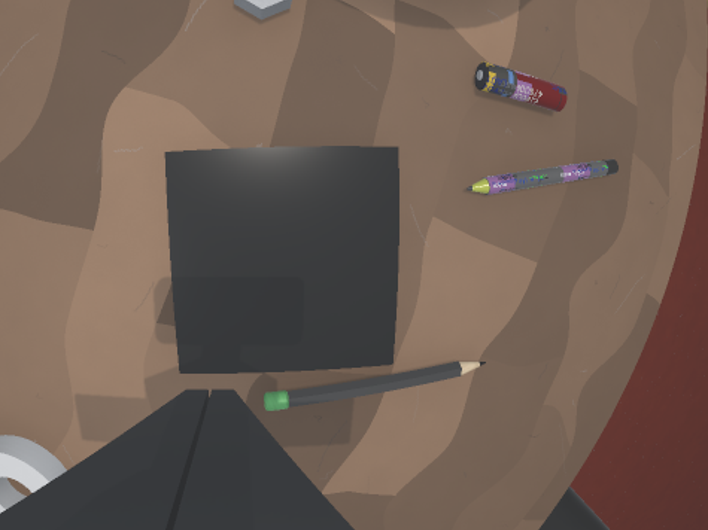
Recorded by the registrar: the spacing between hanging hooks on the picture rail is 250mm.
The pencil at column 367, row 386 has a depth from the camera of 208mm.
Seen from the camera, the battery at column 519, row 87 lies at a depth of 192mm.
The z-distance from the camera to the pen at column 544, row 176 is 209mm.
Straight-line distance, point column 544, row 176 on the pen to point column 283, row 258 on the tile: 138mm.
